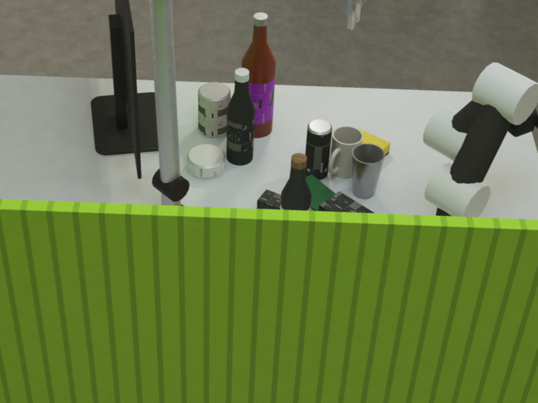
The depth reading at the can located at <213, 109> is 237 centimetres.
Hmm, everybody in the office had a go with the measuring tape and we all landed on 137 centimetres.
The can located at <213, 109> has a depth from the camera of 137 centimetres.
